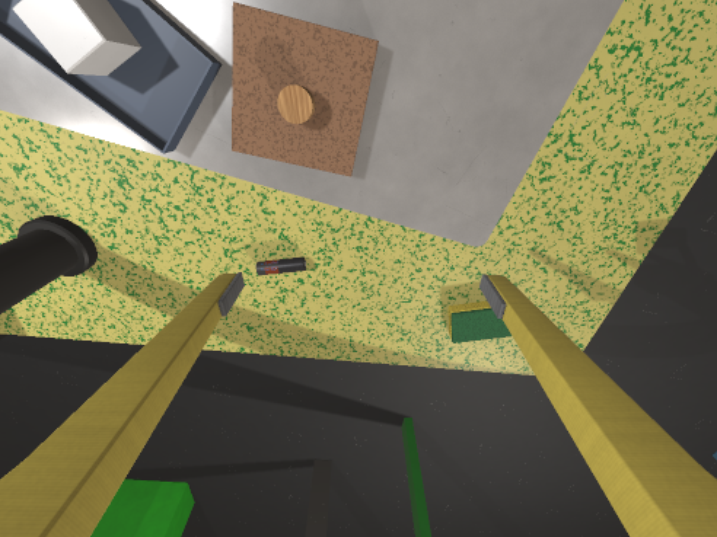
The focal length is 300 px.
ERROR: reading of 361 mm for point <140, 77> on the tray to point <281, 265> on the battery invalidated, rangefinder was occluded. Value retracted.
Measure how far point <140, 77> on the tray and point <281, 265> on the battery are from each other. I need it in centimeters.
26.8 cm.
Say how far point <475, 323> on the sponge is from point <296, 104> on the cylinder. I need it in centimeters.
40.2 cm.
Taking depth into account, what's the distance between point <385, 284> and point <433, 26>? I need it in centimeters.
32.5 cm.
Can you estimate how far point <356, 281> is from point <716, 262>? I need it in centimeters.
160.5 cm.
